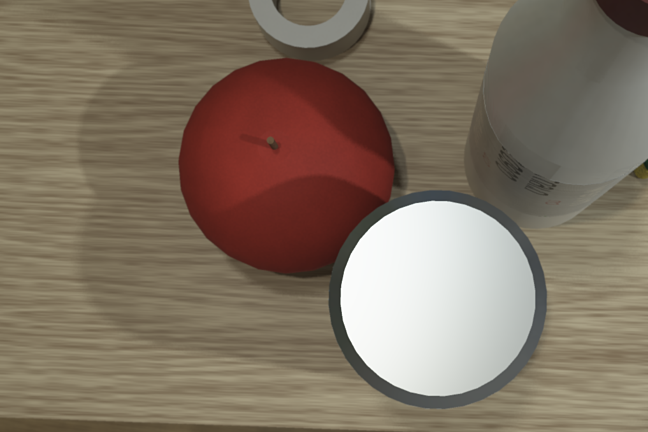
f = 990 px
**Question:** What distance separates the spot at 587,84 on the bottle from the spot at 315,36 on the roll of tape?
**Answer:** About 18.8 centimetres

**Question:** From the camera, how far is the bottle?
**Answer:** About 24.8 centimetres

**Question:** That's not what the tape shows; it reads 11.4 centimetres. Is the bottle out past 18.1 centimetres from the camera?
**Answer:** No

